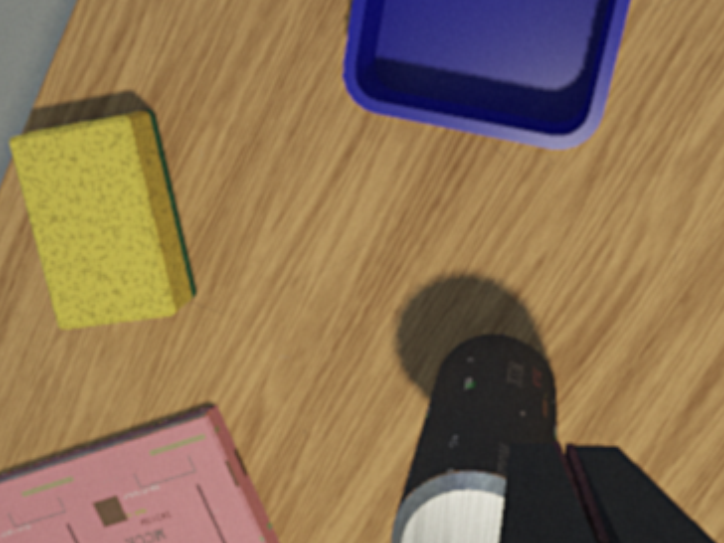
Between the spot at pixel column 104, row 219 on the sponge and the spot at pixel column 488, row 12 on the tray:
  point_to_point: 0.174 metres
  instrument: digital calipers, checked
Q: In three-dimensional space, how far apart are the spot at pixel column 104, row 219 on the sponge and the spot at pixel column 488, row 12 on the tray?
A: 0.174 metres
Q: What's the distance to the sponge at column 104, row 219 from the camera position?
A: around 0.379 metres
